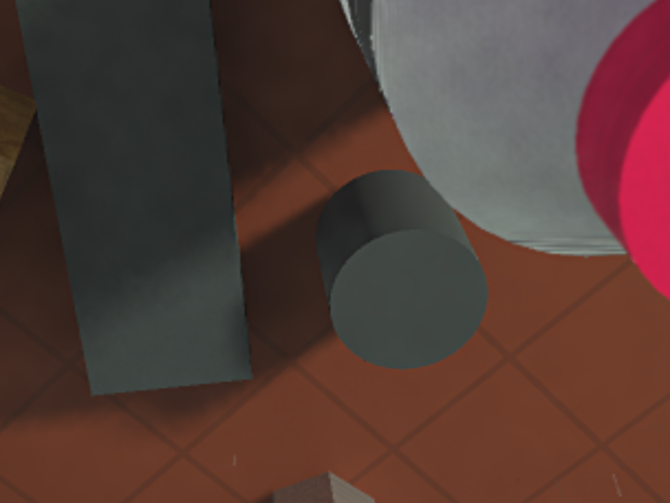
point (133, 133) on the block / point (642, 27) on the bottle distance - 5.2 in
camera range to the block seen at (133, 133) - 8.6 in
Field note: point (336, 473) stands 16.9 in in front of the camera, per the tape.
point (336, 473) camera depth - 16.9 in
